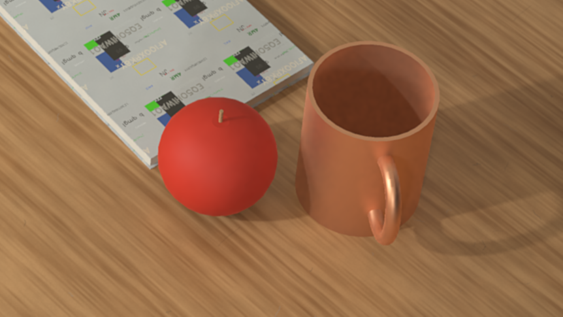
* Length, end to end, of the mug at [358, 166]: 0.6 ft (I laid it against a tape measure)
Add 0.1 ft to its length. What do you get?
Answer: It works out to 0.7 ft.
